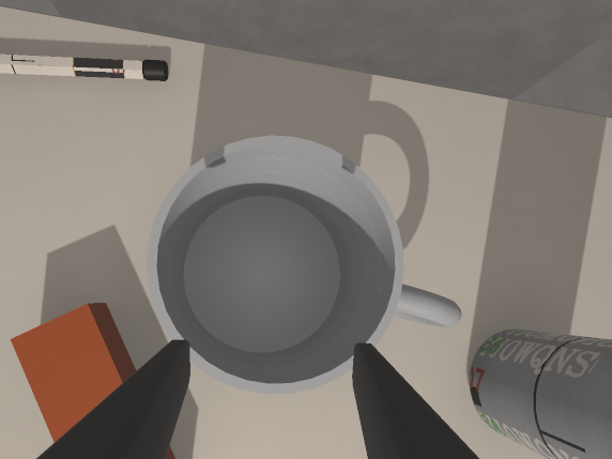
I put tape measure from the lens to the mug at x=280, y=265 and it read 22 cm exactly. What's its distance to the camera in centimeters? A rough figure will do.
22
